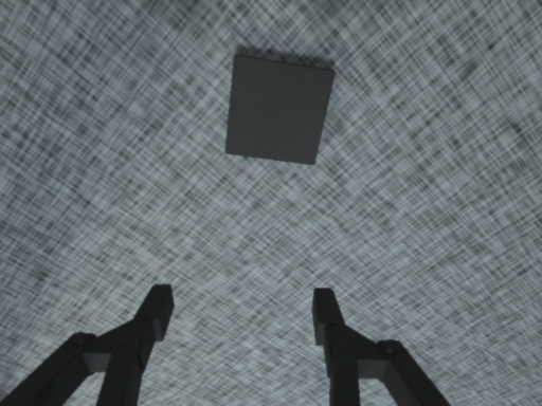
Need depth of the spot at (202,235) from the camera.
266 mm.

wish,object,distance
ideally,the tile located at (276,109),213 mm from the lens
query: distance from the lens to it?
It's about 214 mm away.

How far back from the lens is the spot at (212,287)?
The spot at (212,287) sits about 292 mm away.

